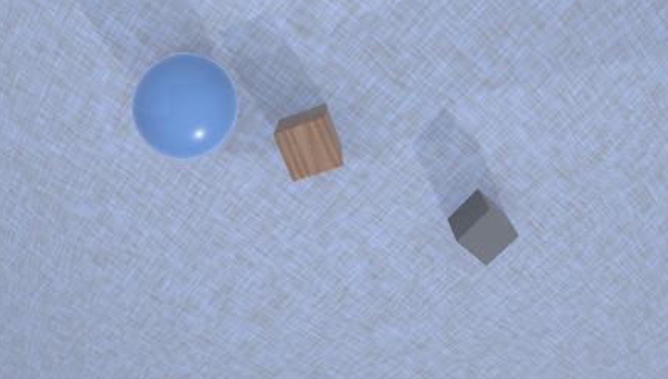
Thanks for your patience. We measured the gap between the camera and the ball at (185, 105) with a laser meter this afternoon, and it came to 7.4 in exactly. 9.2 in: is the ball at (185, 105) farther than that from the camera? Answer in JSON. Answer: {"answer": false}
